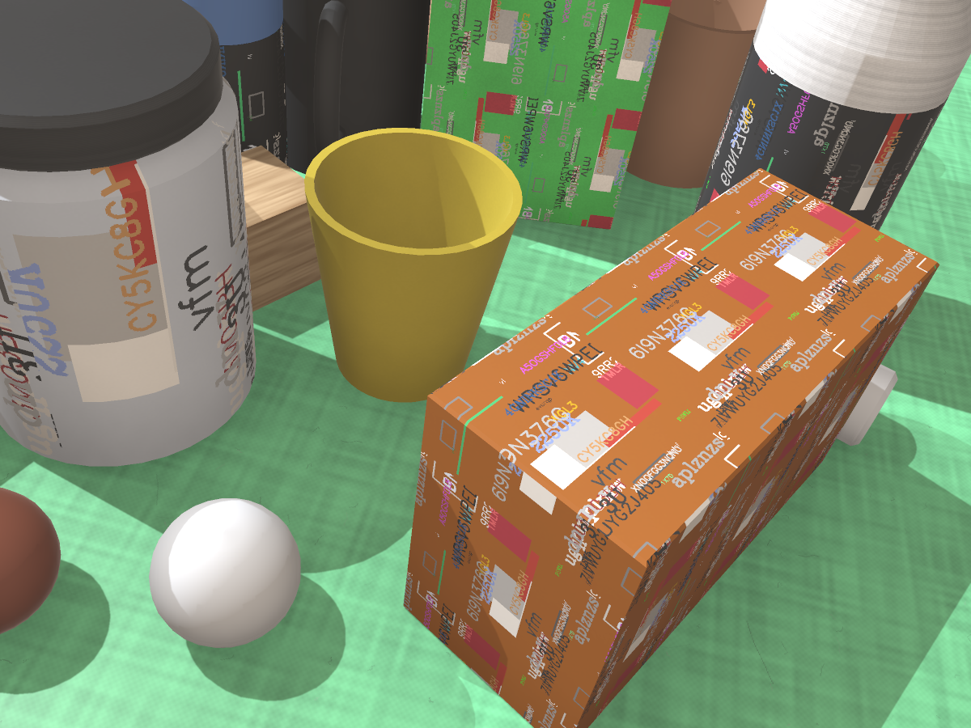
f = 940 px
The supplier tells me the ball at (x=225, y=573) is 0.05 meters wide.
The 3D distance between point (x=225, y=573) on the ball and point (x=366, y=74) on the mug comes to 0.3 meters.
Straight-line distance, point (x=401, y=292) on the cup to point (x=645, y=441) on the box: 0.14 meters.
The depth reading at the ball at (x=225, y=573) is 0.31 meters.
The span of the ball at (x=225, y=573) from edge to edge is 0.05 meters.
